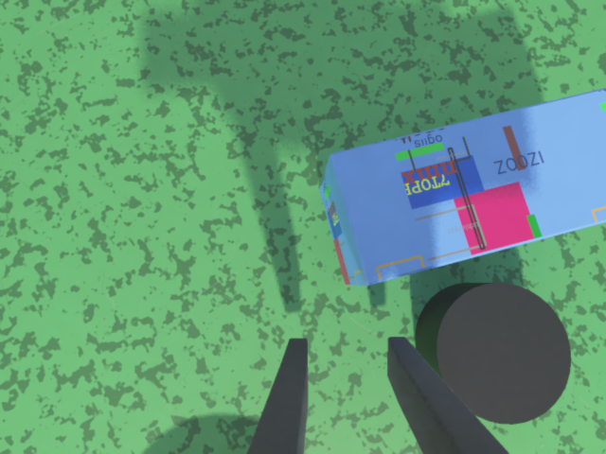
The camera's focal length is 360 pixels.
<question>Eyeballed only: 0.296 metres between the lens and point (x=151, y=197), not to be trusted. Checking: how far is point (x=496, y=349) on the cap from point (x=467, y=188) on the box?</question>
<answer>0.064 metres</answer>
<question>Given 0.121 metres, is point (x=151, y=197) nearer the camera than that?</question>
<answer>No</answer>
